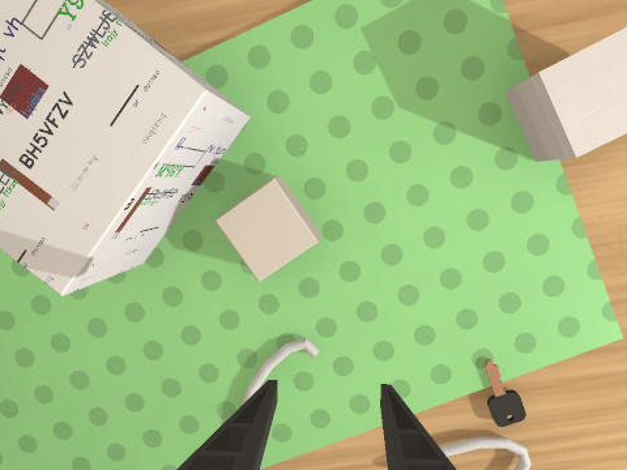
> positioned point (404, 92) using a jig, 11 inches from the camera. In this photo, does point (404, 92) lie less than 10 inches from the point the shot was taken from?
No.
